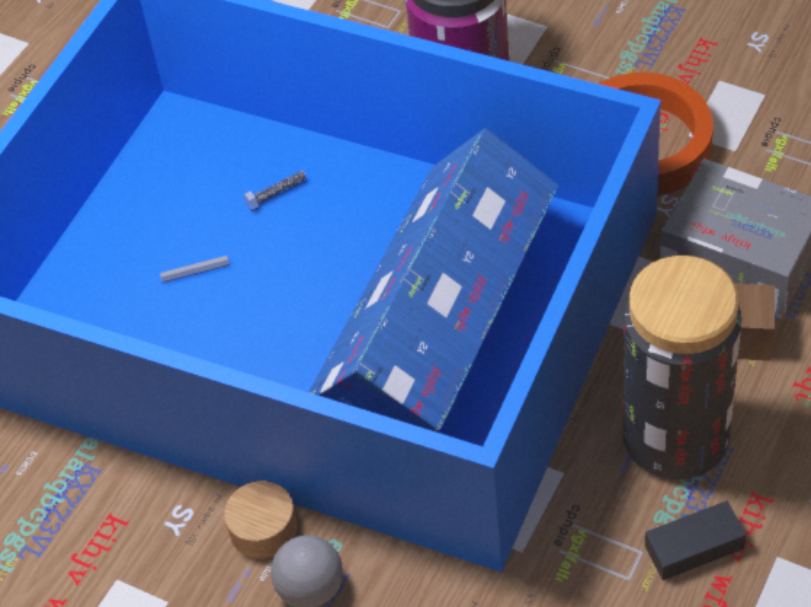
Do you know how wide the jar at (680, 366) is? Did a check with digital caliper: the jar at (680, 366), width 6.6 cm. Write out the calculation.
Real size ≈ 6.6 cm (your figure)
Answer: 6.6 cm
